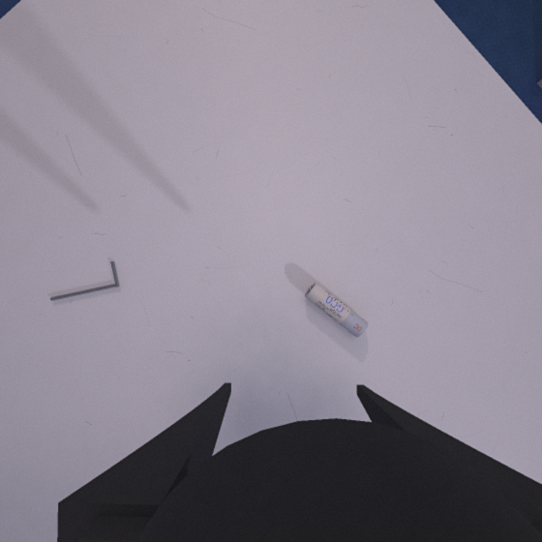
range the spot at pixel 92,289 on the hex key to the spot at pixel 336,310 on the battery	19 centimeters
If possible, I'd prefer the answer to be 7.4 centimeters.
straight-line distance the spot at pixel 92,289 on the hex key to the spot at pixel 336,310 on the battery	19 centimeters
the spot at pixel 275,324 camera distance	22.7 centimeters
